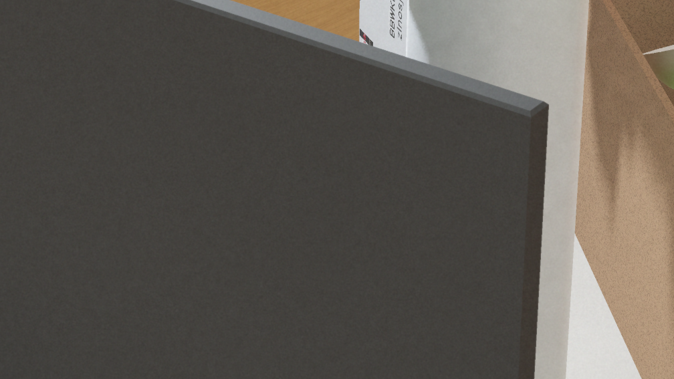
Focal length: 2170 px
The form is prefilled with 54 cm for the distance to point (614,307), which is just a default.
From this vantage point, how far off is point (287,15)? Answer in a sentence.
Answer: The camera sees point (287,15) at a depth of 325.1 cm.
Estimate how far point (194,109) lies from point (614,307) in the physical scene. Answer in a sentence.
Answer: Measured in 3D, the distance from point (614,307) to point (194,109) is 70.3 cm.
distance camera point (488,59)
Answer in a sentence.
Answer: Relative to the camera, point (488,59) sits at a depth of 71.2 cm.
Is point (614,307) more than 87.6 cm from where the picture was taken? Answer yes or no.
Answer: yes
